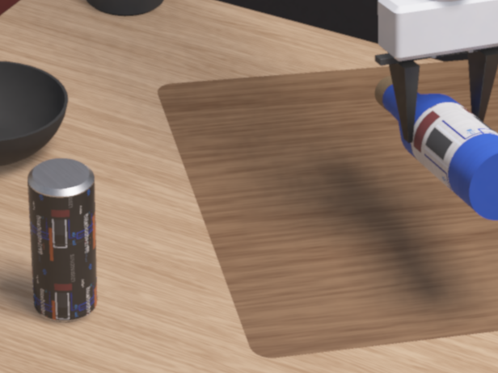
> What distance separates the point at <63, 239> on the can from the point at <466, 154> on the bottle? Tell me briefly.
0.33 m
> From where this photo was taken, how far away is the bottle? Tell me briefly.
About 1.36 m from the camera.
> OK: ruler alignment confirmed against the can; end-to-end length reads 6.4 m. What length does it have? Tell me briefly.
It looks closer to 0.14 m, so I'd double-check that 6.4 m.
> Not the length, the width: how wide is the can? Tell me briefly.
I'd say 0.05 m.
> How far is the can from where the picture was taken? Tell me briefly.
It's 1.35 m away.
